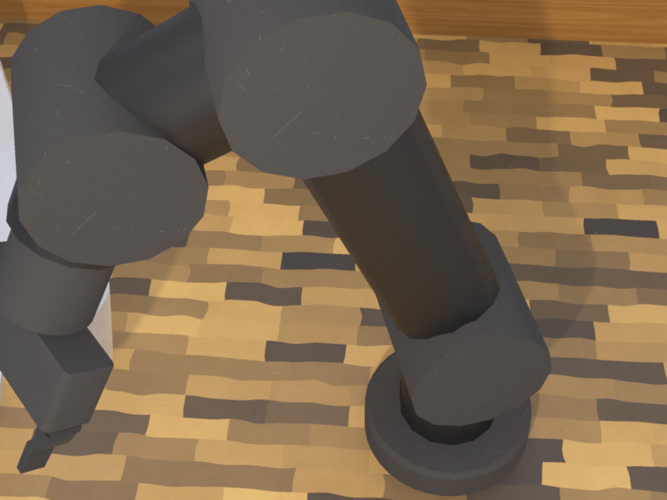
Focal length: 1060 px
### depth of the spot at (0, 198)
1.068 metres

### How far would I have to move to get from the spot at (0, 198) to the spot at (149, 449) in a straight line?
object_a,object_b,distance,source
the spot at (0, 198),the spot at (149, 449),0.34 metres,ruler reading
0.34 metres

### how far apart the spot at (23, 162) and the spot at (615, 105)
0.764 metres

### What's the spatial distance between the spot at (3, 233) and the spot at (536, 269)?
0.52 metres

